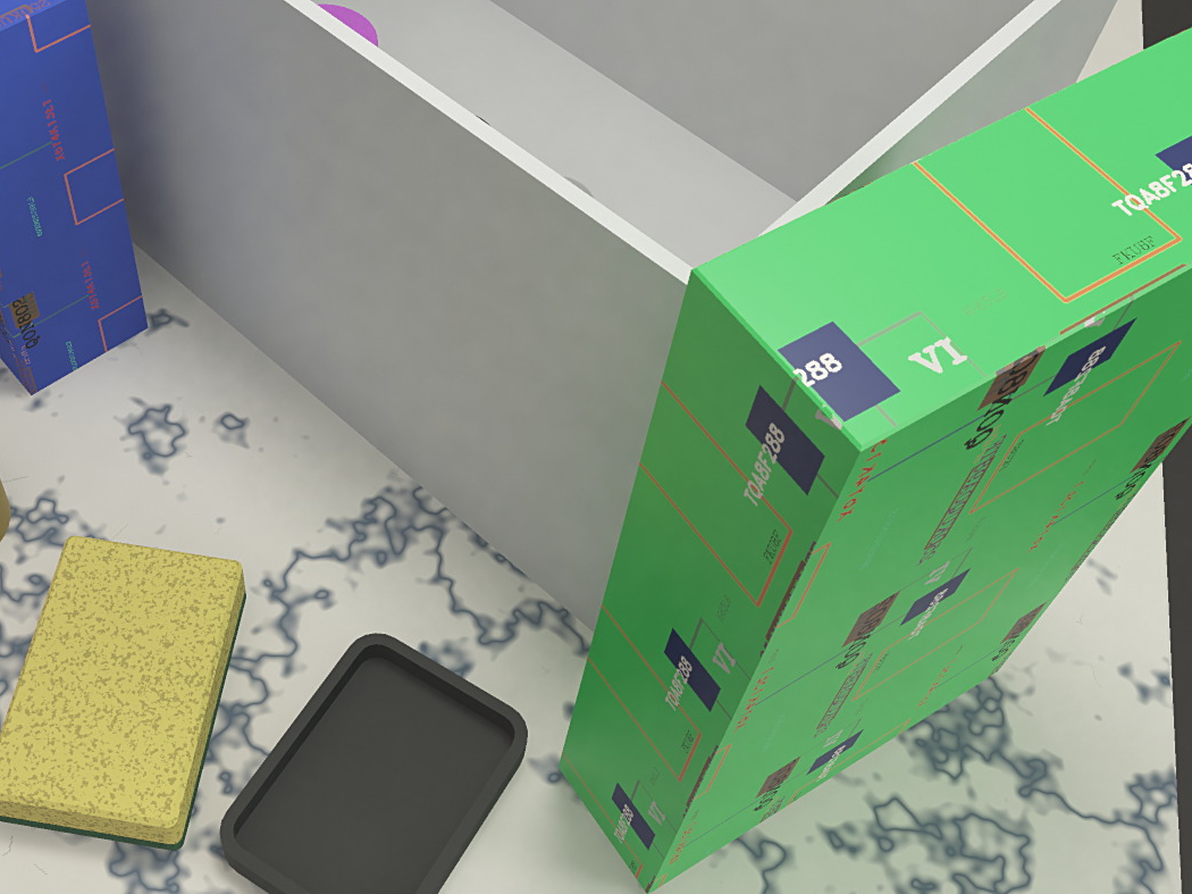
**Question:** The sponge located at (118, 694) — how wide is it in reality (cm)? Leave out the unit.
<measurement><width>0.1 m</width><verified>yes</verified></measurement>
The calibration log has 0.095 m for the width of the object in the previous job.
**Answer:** 10

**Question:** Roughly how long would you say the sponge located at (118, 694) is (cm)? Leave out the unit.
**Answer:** 15

